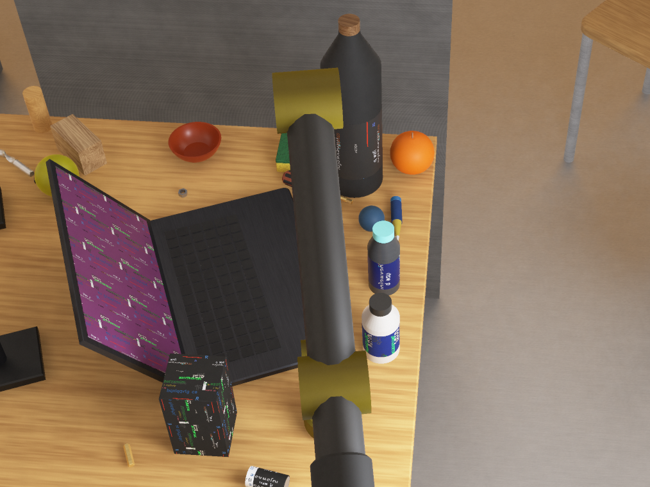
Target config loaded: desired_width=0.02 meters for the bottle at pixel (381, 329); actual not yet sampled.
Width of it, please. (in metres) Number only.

0.05

